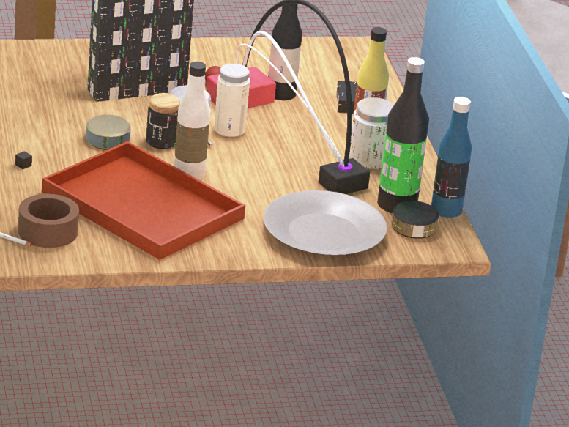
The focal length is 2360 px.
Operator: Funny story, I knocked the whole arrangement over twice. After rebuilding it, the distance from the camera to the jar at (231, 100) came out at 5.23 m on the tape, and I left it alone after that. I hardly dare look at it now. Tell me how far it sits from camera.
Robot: 5.23 m
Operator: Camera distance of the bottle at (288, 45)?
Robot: approximately 5.39 m
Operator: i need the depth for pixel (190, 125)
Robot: approximately 5.03 m
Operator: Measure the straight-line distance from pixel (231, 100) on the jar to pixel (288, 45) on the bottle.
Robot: approximately 0.24 m
